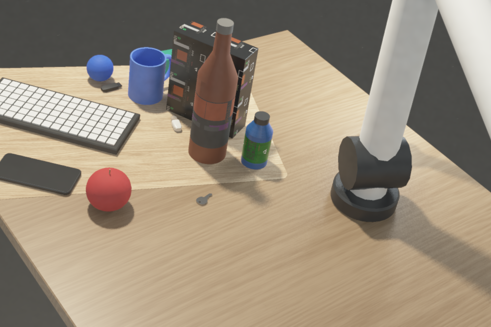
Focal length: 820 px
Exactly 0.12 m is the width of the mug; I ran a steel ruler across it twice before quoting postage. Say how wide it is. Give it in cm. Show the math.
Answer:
Real span = 12.0 cm (your figure)
There's nothing to calculate: the width is 12.0 cm.
